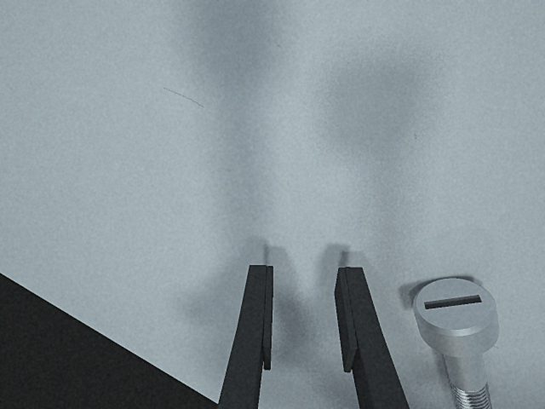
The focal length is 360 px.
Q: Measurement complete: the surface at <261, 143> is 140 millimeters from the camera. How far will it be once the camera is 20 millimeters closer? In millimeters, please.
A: 120 millimeters
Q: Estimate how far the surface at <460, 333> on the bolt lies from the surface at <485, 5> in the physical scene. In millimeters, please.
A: 110 millimeters
